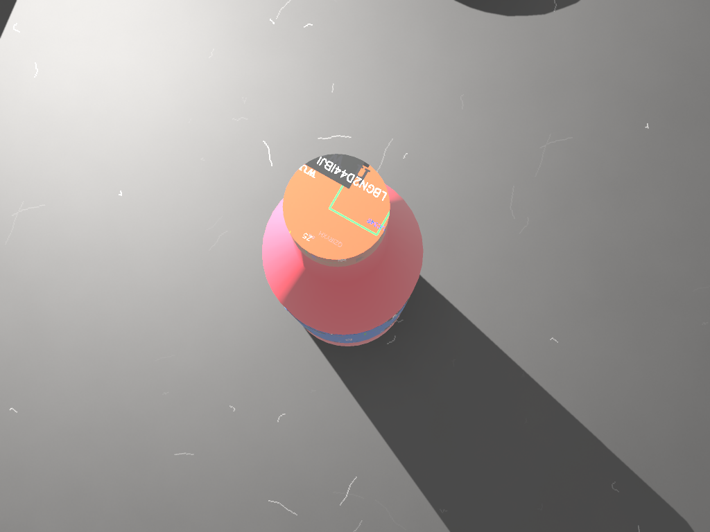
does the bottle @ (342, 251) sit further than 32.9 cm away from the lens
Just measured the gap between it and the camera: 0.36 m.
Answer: yes
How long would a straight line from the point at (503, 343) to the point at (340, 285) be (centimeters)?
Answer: 25.1 cm
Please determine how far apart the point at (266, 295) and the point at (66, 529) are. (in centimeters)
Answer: 19.8 cm
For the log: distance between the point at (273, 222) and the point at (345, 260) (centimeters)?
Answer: 11.3 cm
